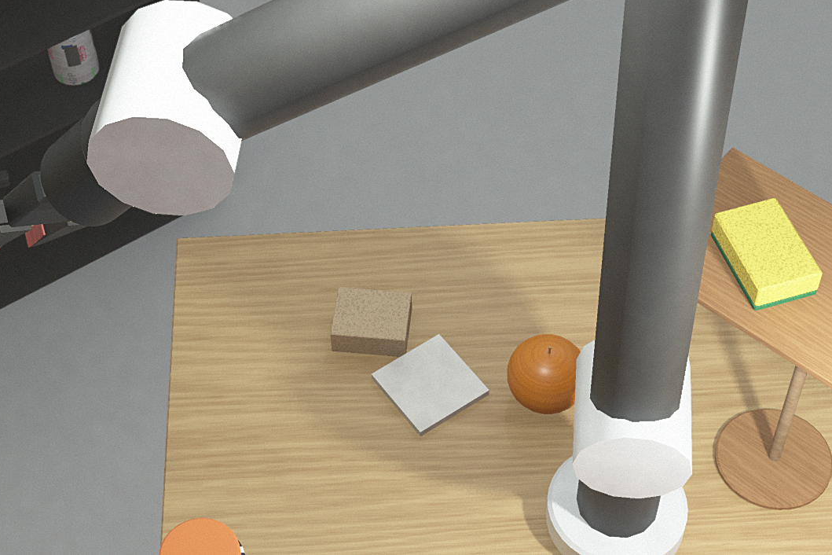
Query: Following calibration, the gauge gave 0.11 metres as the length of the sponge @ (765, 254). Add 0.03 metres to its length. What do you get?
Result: 0.14 metres
